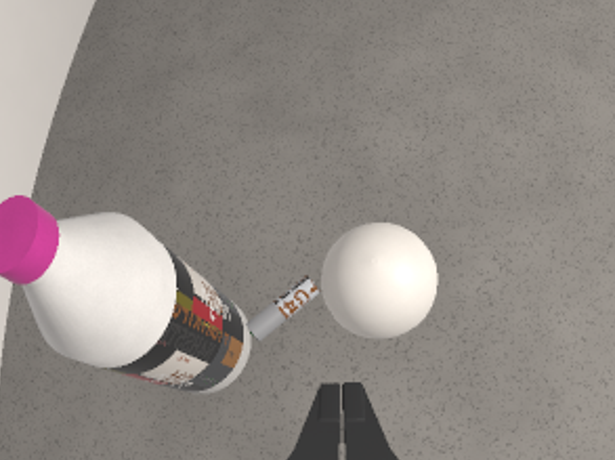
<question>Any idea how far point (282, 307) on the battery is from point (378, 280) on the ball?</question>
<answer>81 millimeters.</answer>
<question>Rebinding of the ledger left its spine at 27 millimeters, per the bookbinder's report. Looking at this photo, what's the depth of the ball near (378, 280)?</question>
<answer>256 millimeters.</answer>
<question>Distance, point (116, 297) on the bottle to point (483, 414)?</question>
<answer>215 millimeters.</answer>
